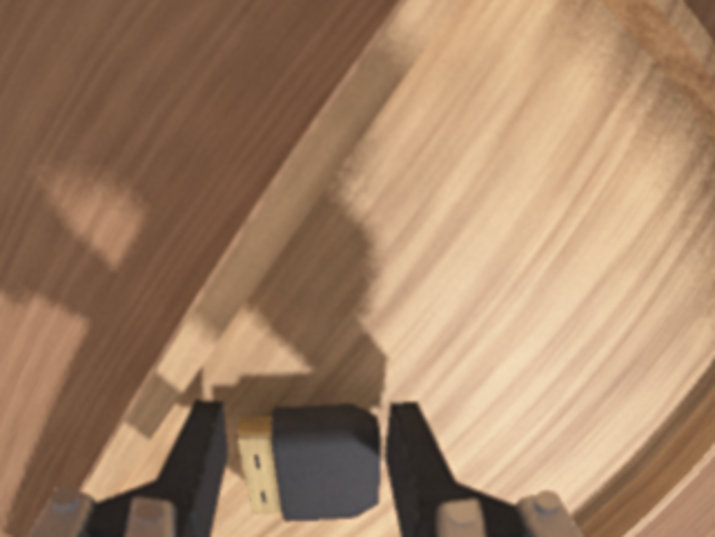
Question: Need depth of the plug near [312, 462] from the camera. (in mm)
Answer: 99 mm

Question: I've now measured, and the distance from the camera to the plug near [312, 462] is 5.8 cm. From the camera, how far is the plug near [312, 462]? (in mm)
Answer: 58 mm

